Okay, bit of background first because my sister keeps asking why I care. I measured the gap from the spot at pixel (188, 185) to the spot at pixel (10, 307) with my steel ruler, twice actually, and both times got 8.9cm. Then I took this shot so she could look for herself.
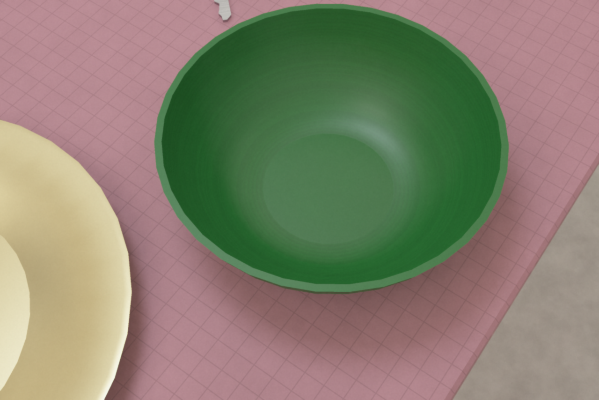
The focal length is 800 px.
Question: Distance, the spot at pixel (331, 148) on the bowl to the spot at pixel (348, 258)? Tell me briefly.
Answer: Straight line: 5.8cm.

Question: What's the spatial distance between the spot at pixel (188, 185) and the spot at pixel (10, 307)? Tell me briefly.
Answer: It's 8.9cm, as stated.

